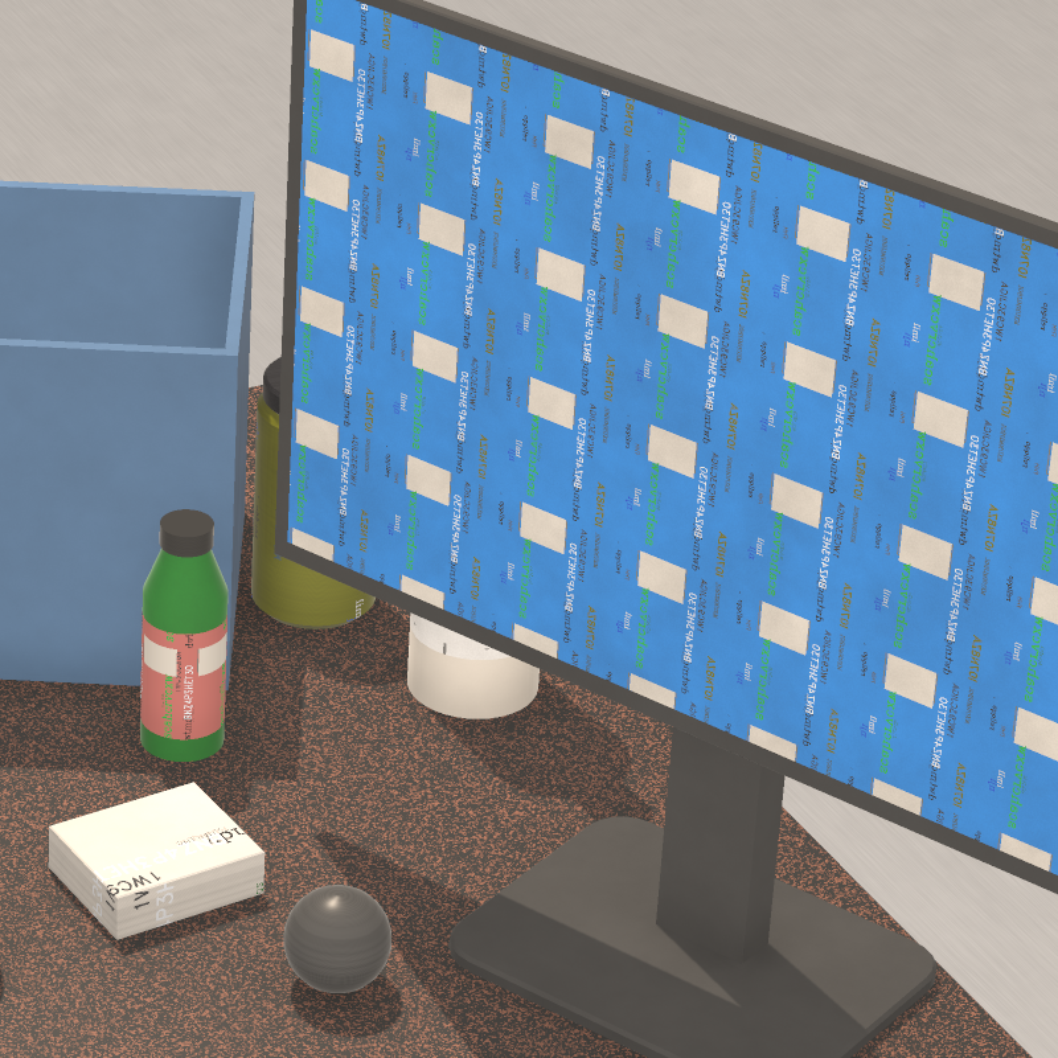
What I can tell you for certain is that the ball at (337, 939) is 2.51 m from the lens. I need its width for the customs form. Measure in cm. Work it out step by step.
Depth = 251.0 cm (as stated)
Endpoints: (284, 938), (390, 938)
Size in the image = 390 − 284 = 106 px
Focal length ≈ 4830 px
True size = depth × size in the image ÷ focal length = 251.0 × 106 ÷ 4830 = 5.5 cm
